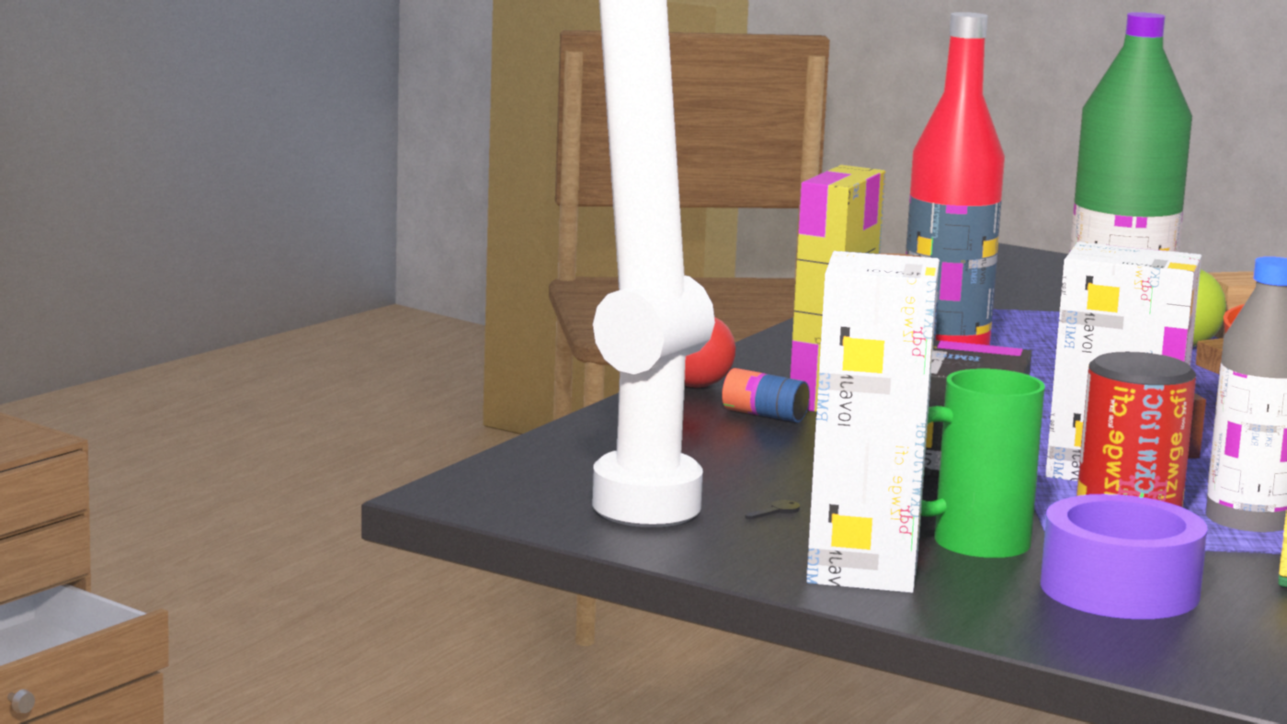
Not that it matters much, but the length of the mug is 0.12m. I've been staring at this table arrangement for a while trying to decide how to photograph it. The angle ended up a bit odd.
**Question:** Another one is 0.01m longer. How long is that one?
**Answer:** 0.13m

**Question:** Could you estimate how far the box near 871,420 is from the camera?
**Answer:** about 1.47m

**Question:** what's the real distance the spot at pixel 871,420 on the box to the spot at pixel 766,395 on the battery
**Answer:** about 0.35m

